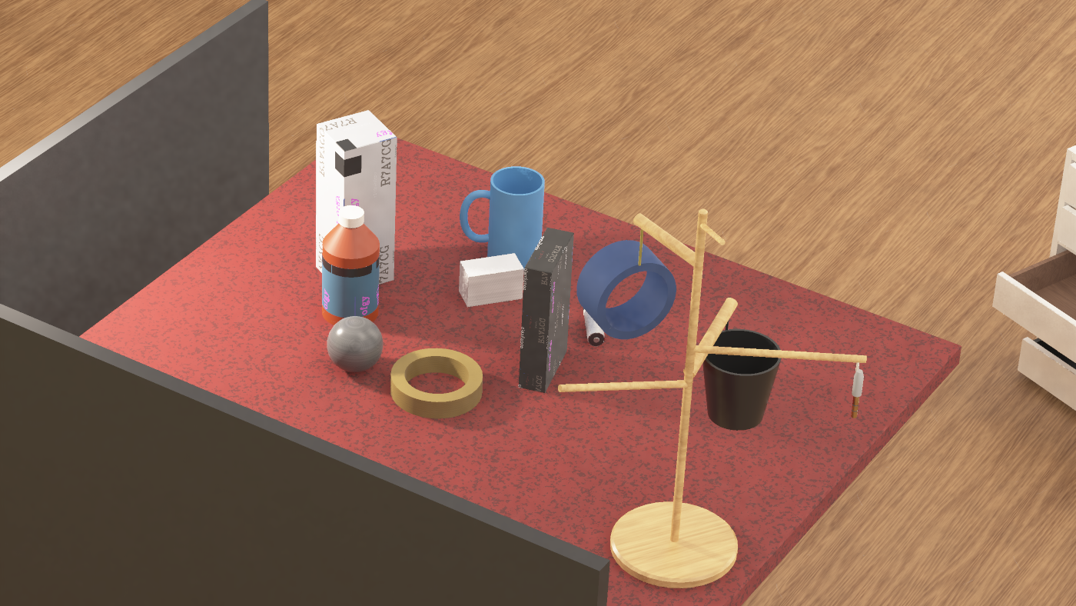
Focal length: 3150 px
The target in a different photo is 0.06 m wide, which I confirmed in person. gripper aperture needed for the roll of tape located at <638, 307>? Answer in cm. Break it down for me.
Depth ≈ 335.7 cm
Opposite edges: (593, 319), (659, 259)
Size in pixels = √((659 - 593)² + (319 - 259)²) = 89 px
Actual size = depth · size in pixels / focal length = 335.7 · 89 / 3150 = 9.5 cm
